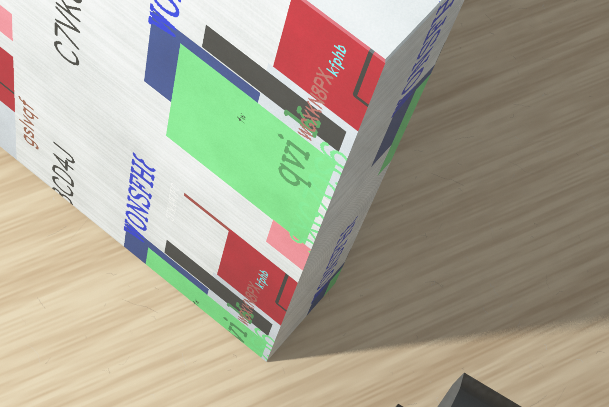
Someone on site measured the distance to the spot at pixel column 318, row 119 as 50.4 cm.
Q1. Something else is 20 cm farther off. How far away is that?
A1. 70.4 cm

